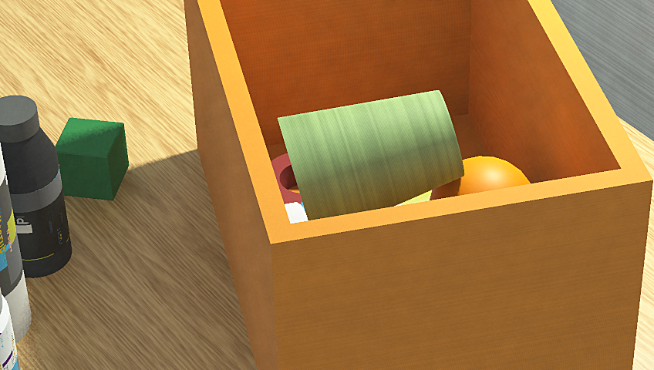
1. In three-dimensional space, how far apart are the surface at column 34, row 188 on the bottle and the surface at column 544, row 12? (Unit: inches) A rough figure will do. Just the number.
13
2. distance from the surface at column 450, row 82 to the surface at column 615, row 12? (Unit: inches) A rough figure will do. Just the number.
13
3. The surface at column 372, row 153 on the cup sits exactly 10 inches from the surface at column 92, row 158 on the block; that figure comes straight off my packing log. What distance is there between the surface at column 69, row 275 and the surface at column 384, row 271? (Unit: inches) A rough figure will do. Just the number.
10
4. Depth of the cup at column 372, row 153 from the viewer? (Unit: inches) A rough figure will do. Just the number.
34
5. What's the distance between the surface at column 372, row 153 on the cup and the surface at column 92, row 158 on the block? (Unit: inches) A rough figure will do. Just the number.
10
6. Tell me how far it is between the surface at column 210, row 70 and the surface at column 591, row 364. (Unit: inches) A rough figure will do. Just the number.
10
